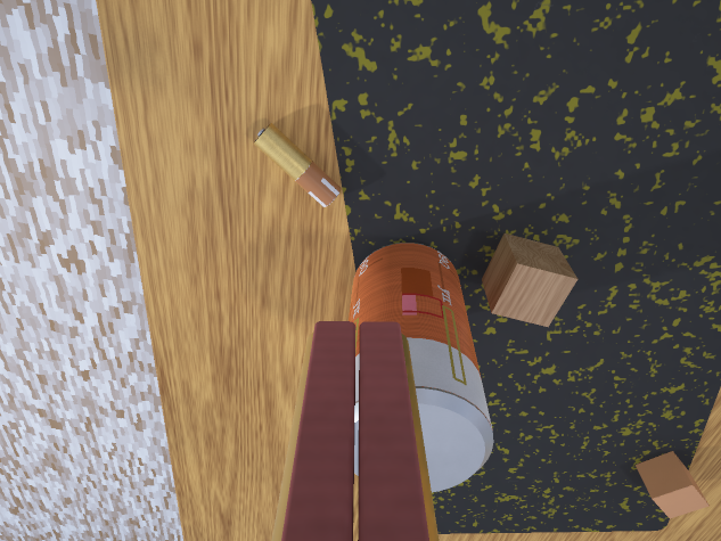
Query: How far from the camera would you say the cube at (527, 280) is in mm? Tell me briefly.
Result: Depth: 247 mm.
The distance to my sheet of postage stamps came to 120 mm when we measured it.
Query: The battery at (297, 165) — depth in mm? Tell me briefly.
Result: Somewhere near 241 mm.
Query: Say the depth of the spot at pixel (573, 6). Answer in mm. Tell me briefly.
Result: About 208 mm from the camera.
